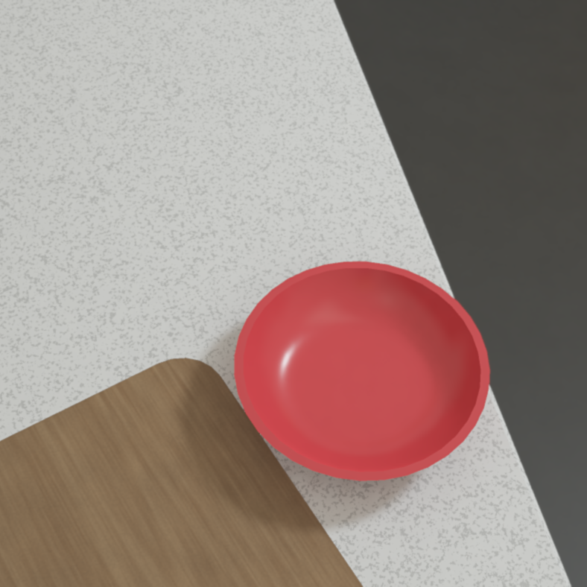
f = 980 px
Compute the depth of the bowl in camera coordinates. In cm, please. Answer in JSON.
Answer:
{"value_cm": 33.9}
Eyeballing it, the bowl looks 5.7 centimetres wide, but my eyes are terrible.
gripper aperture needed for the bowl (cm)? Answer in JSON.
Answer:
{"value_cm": 8.4}
